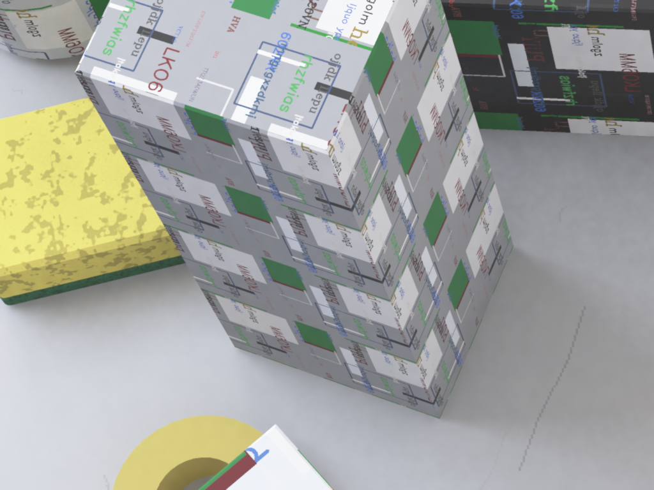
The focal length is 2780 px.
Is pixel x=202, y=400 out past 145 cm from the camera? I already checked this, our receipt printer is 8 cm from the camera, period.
nope
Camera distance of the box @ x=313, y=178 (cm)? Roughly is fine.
75 cm
